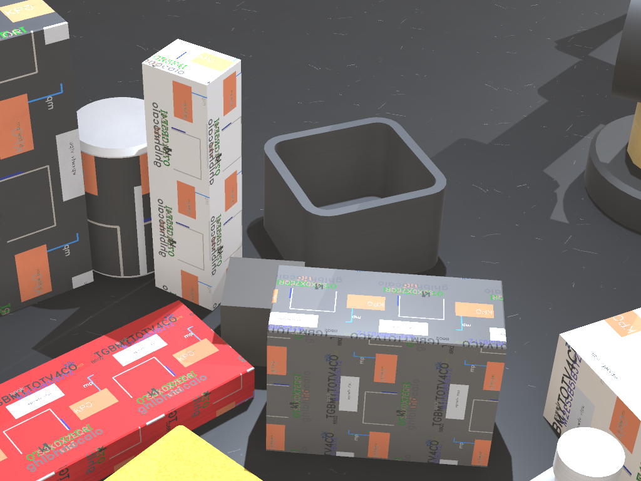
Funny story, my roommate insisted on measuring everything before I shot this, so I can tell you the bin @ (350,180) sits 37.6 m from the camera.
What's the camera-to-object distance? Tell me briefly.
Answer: 37.6 m can't be right. It looks like about 37.6 in.
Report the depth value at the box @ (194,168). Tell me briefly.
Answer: Its depth is about 31.2 in.
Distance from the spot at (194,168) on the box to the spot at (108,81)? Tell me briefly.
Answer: It comes to 13.4 in.
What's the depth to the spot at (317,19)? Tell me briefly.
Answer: 47.6 in.
